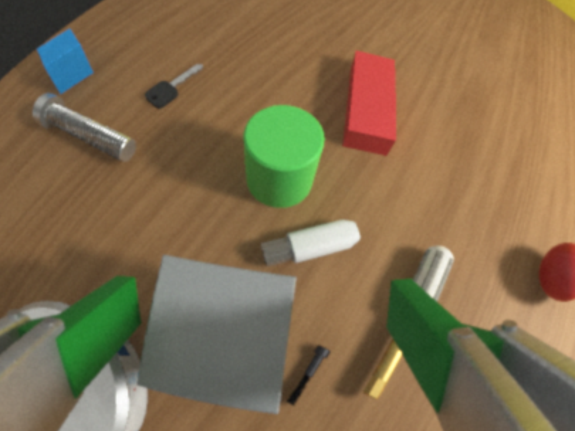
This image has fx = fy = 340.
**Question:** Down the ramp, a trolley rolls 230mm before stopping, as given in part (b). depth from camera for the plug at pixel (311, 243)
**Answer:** 178mm

